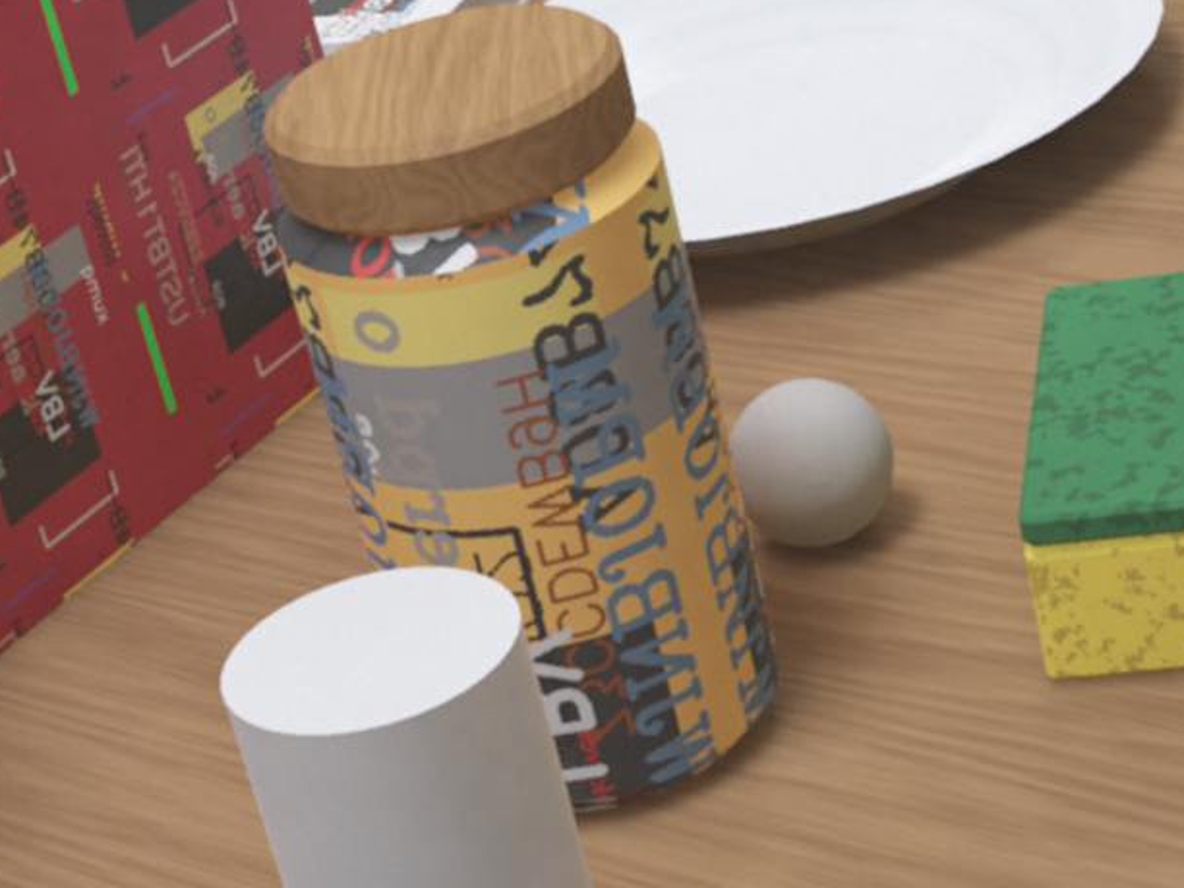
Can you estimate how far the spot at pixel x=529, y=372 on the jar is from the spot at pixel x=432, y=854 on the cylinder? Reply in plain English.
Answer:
Just about 0.094 m.
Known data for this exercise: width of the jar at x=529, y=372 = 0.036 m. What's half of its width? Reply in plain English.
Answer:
Going by the figure you gave, it's 0.018 m.
